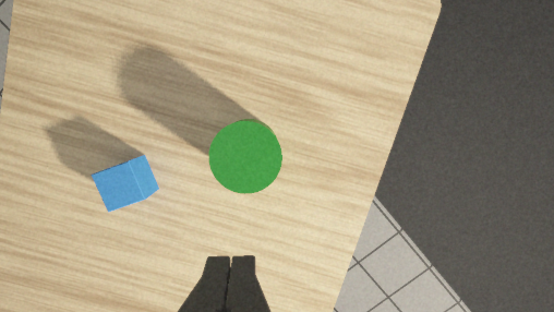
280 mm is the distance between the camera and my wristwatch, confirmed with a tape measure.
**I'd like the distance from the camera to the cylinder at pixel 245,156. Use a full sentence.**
The cylinder at pixel 245,156 has a depth from the camera of 224 mm.

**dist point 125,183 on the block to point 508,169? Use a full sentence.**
Between point 125,183 on the block and point 508,169, the distance is 1393 mm.

